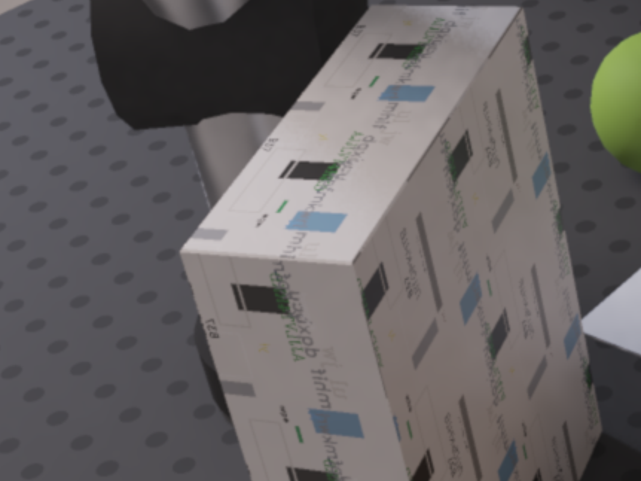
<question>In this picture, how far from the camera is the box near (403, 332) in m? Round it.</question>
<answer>0.63 m.</answer>
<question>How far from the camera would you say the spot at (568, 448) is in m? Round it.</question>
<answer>0.78 m.</answer>
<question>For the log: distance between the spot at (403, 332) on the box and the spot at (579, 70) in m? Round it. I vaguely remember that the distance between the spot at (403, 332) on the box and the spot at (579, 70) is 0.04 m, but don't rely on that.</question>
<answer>0.47 m.</answer>
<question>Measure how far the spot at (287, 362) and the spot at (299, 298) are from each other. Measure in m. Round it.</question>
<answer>0.03 m.</answer>
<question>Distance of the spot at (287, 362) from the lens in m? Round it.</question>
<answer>0.63 m.</answer>
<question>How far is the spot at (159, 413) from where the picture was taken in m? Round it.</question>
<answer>0.9 m.</answer>
